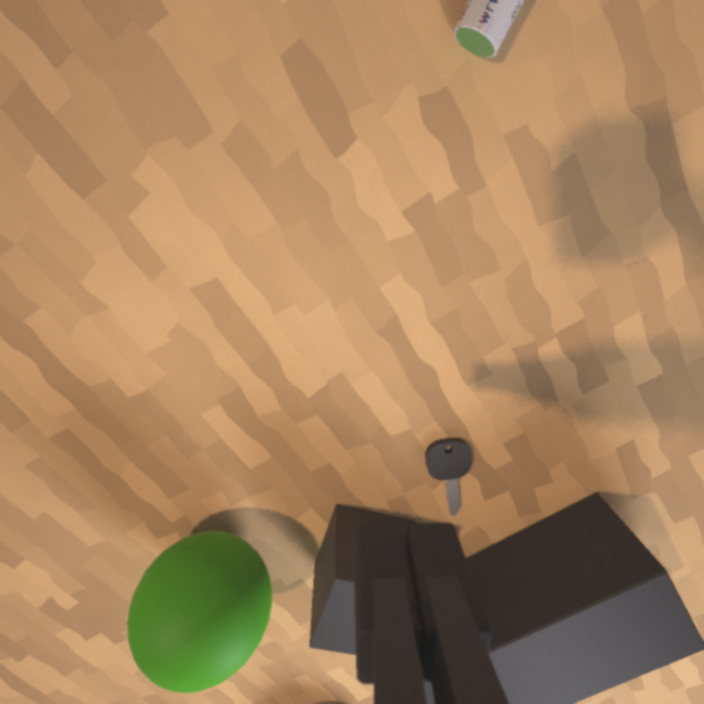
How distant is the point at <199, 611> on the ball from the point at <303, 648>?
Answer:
11 cm
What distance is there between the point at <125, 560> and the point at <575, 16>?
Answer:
28.4 cm
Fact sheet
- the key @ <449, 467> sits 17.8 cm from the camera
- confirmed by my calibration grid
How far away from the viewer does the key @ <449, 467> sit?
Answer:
17.8 cm
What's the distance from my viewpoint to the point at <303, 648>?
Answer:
22.3 cm
